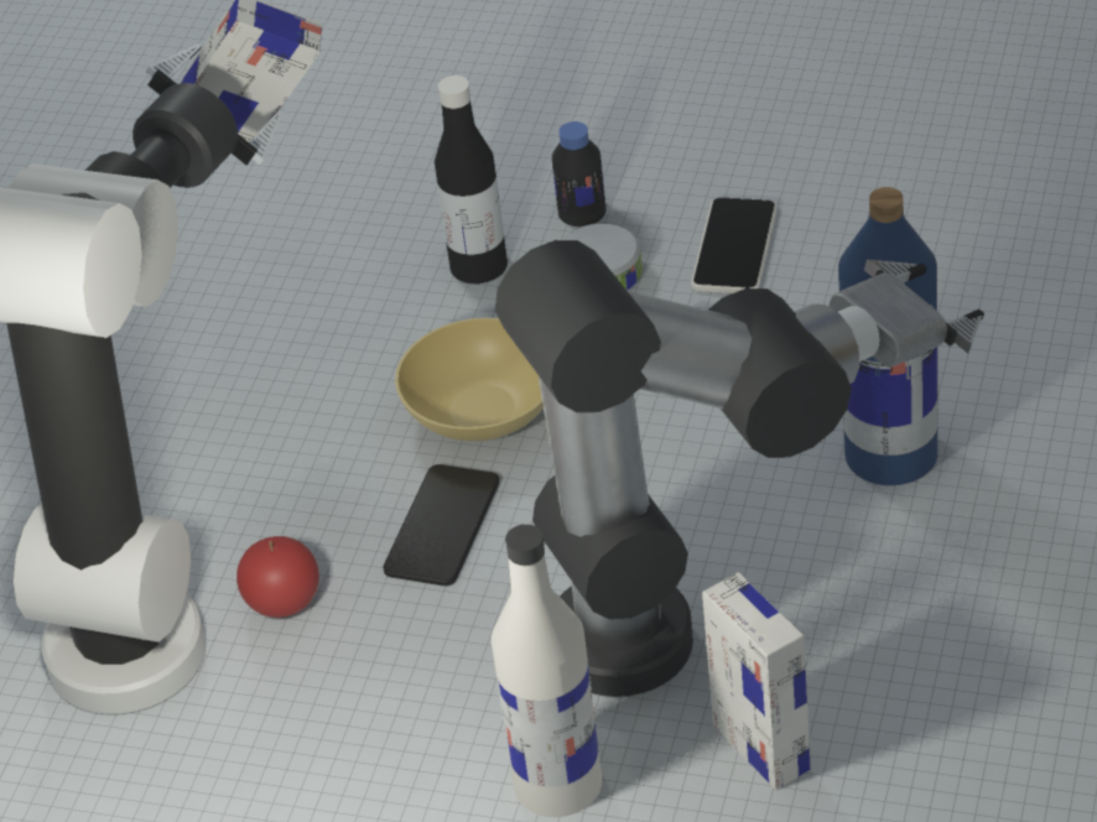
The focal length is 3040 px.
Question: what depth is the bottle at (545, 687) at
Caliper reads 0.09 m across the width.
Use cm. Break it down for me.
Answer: True size = 9.0 cm (from the question)
Opposite edges: (497, 676), (587, 664)
Size in pixels = sqrt((587 - 497)**2 + (676 - 664)**2) = 91 px
Depth = focal length * true size / size in pixels = 3040 * 9.0 / 91 = 300.7 cm
